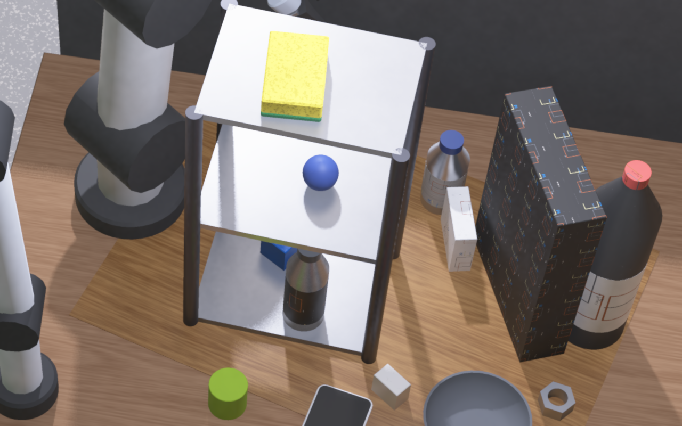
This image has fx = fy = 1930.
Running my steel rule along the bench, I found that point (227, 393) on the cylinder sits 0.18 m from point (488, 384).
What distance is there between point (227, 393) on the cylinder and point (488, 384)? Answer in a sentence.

I get 0.18 m.

